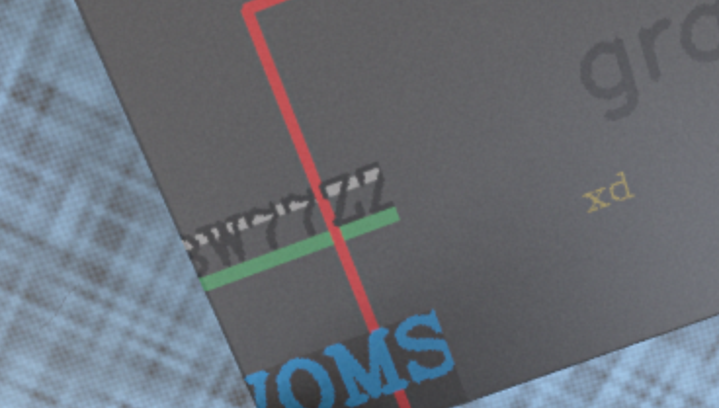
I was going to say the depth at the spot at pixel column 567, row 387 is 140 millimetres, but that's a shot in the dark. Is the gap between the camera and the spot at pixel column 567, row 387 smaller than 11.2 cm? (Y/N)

N

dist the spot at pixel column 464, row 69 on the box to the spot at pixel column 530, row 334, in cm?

Measured in 3D, the distance from the spot at pixel column 464, row 69 on the box to the spot at pixel column 530, row 334 is 4.1 cm.

